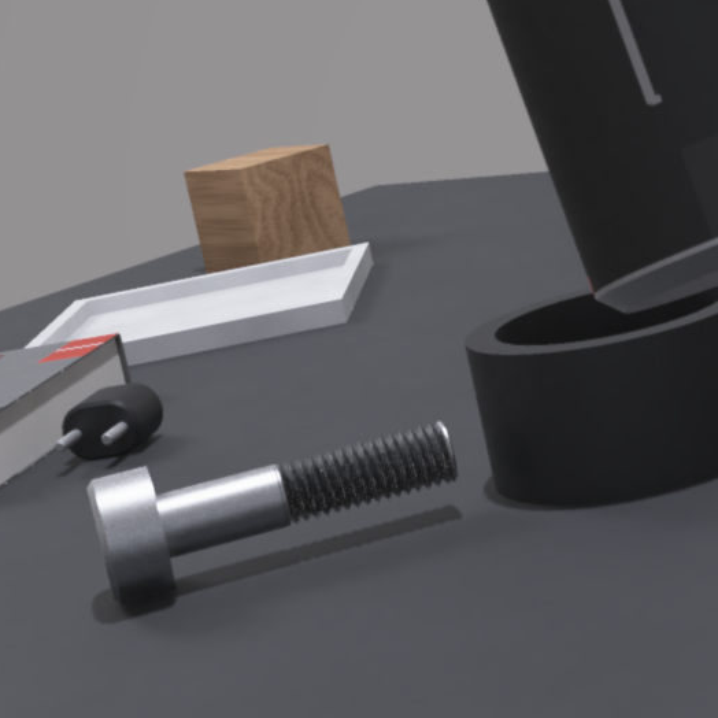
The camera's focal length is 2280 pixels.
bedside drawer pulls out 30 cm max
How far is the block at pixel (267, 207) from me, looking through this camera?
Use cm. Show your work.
Actual size ≈ 8.4 cm
Endpoints: (194, 222), (337, 191)
Size in the image = √((337 − 194)² + (222 − 191)²) = 146 px
Distance from the camera = focal length × actual size / size in the image = 2280 × 8.4 / 146 = 131.2 cm
